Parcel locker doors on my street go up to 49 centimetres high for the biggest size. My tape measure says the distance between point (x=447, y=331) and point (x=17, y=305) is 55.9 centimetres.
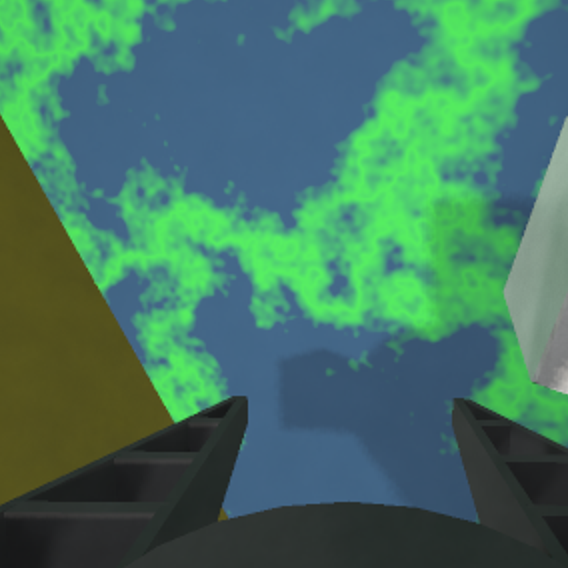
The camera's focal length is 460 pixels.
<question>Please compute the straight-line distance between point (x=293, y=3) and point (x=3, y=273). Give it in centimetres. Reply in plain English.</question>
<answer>The segment joining point (x=293, y=3) and point (x=3, y=273) has a length of 55.1 centimetres.</answer>
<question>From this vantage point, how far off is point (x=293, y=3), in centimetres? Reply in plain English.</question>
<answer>The range from the camera to point (x=293, y=3) is 16.6 centimetres.</answer>
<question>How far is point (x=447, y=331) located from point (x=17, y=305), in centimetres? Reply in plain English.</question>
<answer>The Euclidean distance from point (x=447, y=331) to point (x=17, y=305) measures 55.9 centimetres.</answer>
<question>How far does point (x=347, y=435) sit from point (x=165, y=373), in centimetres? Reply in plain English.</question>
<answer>The Euclidean distance from point (x=165, y=373) to point (x=347, y=435) measures 9.2 centimetres.</answer>
